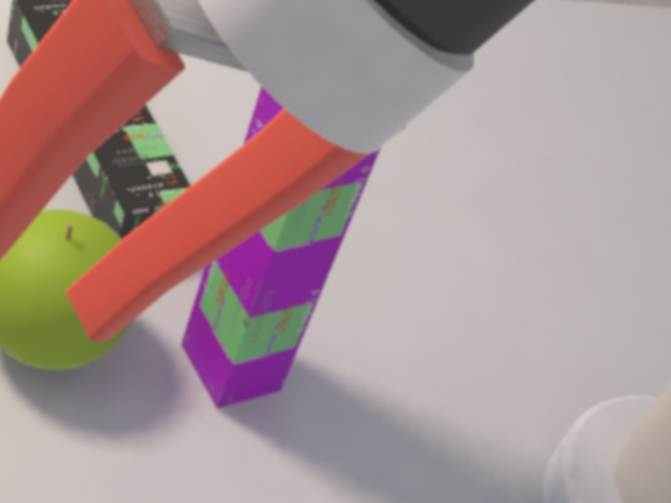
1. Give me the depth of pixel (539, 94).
100 centimeters
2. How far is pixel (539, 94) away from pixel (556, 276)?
18.3 centimeters
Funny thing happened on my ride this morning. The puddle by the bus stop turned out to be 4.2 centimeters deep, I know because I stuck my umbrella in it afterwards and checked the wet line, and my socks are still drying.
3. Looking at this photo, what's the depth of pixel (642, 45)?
108.3 centimeters
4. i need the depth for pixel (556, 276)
87.1 centimeters
